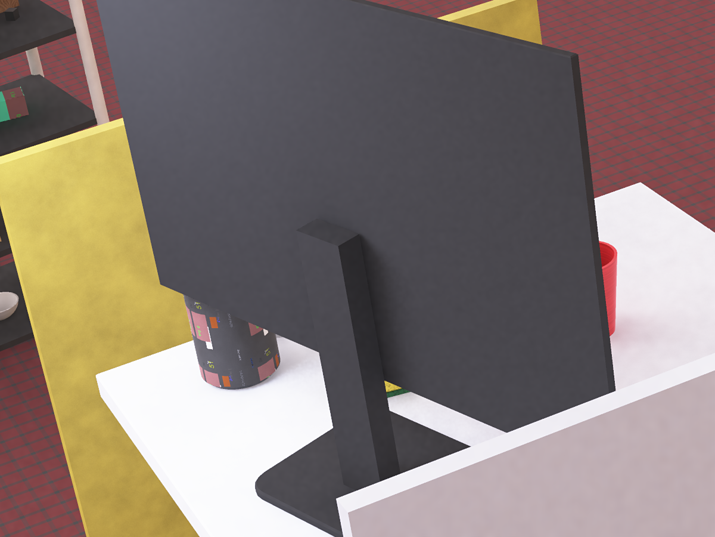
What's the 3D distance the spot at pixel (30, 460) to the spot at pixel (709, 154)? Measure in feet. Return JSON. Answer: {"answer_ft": 4.7}
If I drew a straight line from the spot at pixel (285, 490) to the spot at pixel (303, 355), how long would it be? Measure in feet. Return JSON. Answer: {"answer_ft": 0.9}
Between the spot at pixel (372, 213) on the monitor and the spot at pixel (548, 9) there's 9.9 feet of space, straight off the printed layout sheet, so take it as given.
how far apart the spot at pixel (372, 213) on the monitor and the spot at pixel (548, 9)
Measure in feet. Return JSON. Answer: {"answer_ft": 9.9}
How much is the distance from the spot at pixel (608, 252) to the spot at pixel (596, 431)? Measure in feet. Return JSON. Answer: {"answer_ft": 2.2}
